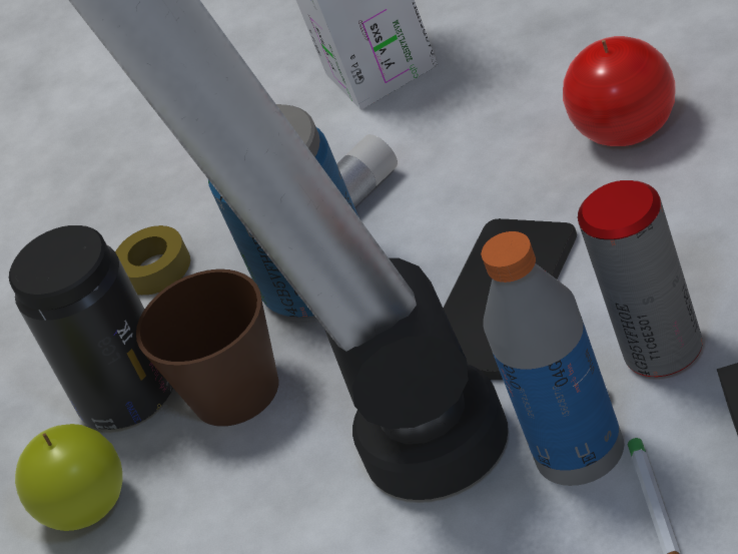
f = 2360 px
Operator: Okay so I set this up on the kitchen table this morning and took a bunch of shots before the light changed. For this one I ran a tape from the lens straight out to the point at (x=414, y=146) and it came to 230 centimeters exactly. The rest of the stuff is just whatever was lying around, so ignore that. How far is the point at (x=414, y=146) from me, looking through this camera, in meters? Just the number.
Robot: 2.3
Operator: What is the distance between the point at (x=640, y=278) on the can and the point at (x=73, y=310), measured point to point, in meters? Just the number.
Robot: 0.49
